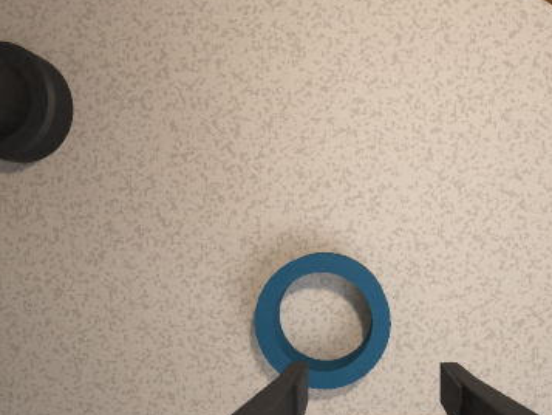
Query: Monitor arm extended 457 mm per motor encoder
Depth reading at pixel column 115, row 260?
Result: 321 mm
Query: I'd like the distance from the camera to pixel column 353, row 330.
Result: 266 mm
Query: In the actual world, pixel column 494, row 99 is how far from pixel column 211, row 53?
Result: 228 mm
